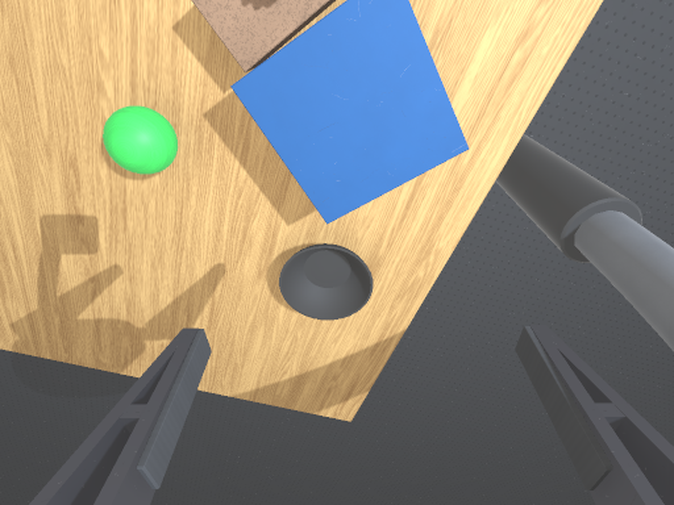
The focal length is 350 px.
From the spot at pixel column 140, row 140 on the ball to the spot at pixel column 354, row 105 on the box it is 8 inches.
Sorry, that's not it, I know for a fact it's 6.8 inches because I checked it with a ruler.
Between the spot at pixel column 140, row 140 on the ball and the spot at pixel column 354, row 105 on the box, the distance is 6.8 inches.
